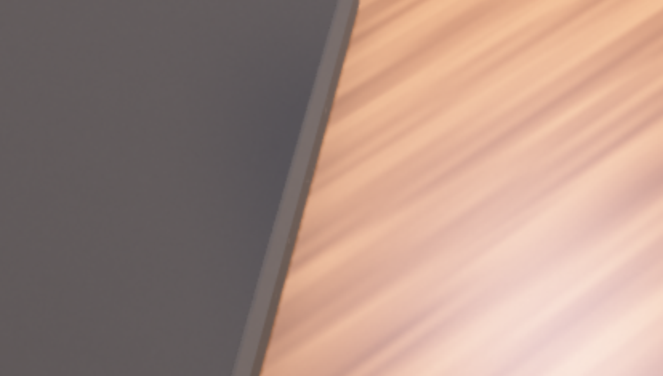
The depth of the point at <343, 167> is 20 cm.
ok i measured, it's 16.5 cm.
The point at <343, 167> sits 16.5 cm from the camera.
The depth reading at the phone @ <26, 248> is 15 cm.
